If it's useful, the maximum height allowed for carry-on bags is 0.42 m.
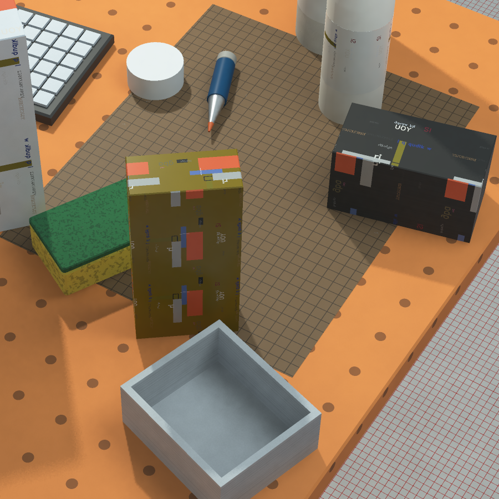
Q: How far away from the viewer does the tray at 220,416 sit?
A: Estimated at 1.164 m.
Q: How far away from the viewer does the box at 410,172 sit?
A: It's 1.243 m away.
